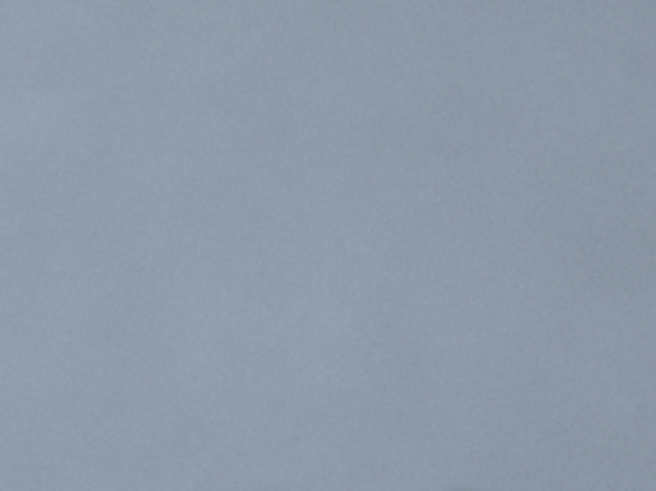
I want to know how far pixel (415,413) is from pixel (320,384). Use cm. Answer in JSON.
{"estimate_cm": 2.1}

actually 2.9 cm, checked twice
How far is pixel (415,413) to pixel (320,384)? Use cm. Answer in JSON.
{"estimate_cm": 2.9}

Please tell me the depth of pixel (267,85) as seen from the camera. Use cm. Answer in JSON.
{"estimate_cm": 33.1}

